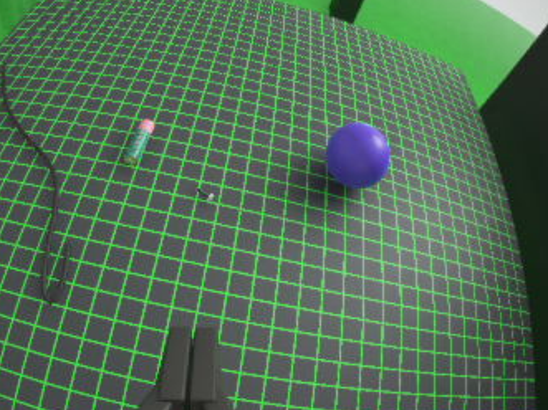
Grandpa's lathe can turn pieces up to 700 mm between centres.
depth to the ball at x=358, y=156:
351 mm
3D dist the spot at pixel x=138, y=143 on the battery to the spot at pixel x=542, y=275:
584 mm
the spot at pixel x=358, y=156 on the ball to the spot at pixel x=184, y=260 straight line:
183 mm
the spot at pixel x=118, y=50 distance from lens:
429 mm
